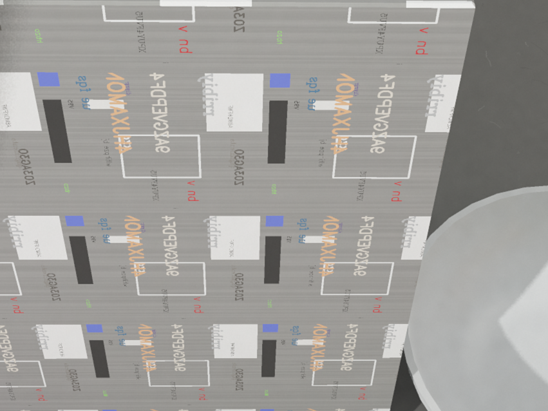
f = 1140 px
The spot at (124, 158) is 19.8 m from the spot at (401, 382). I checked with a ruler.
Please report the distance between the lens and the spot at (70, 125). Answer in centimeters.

30 cm

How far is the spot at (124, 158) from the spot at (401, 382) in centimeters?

It looks closer to 19.8 cm, so I'd double-check that 19.8 m.

